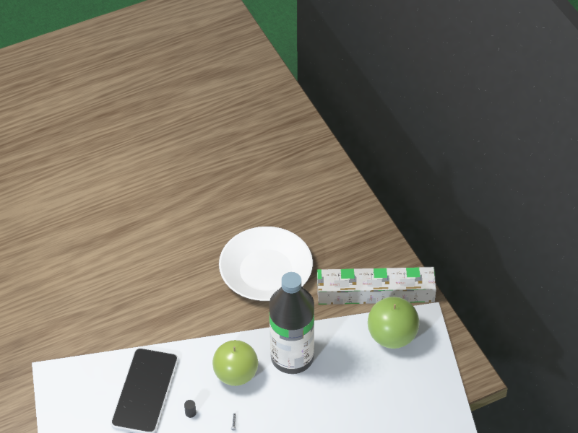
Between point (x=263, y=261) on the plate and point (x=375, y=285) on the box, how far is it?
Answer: roughly 0.2 m
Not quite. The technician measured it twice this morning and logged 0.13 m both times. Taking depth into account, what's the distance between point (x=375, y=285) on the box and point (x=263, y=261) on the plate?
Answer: 0.13 m
